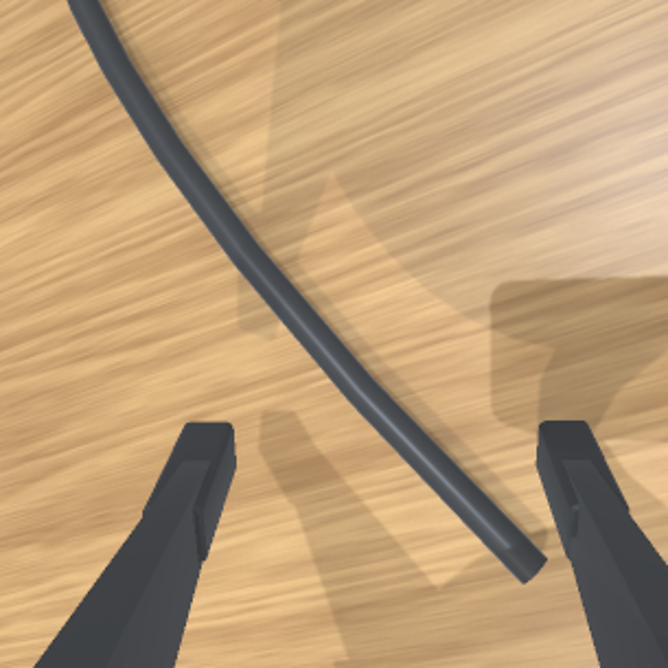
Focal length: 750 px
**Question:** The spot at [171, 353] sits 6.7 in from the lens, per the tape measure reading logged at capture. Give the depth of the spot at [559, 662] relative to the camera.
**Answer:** About 5.6 in

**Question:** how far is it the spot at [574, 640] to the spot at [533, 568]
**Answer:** About 0.7 in

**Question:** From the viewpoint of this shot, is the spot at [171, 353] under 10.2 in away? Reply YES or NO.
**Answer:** YES

